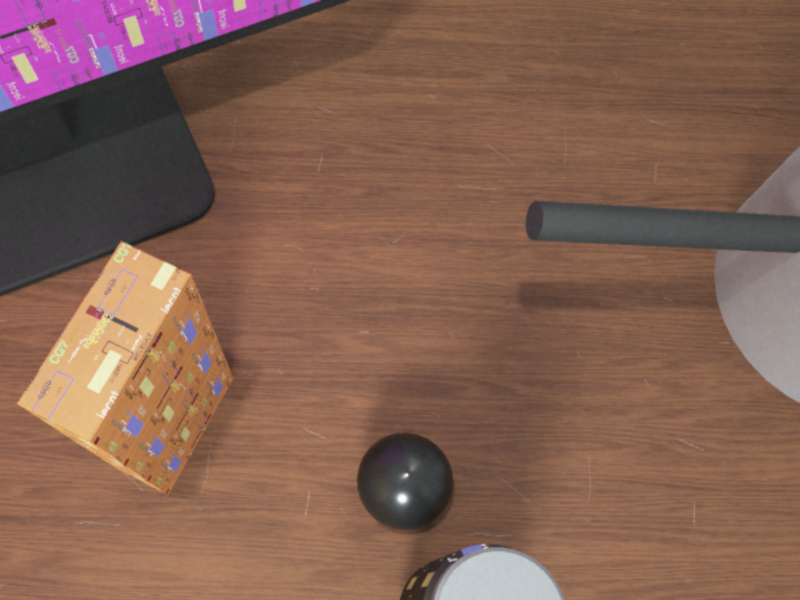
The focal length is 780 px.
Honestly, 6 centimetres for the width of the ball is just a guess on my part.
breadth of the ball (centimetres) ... 5.8
